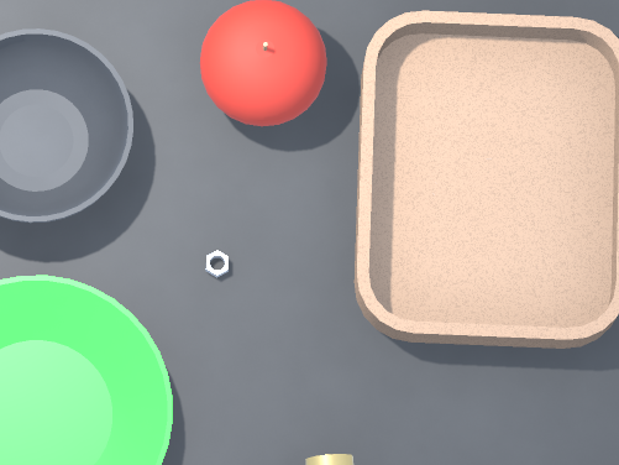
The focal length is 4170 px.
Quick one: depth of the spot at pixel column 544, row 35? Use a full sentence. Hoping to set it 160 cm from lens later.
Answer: The distance from the camera to the spot at pixel column 544, row 35 is 241 cm.
